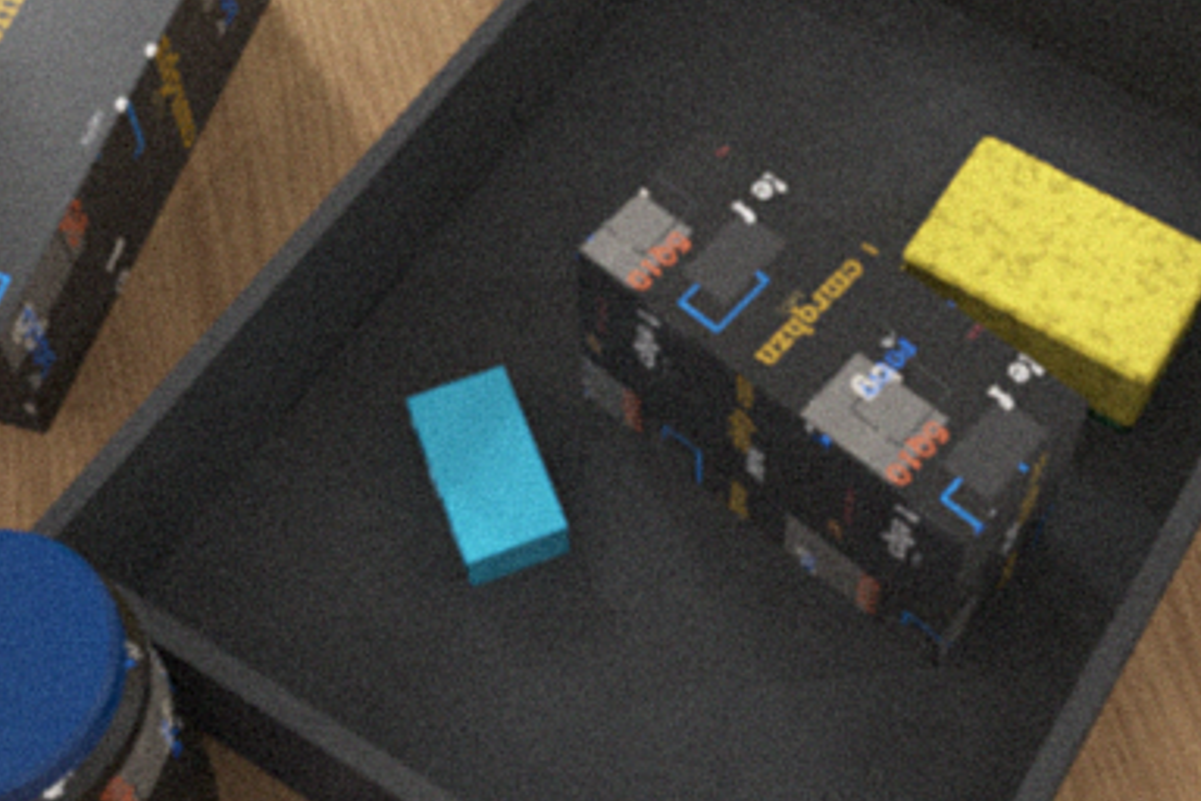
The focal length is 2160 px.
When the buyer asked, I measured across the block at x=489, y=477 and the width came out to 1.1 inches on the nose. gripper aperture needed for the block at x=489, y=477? 1.1 inches
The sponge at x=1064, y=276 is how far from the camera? 24.5 inches
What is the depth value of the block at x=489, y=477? 23.4 inches
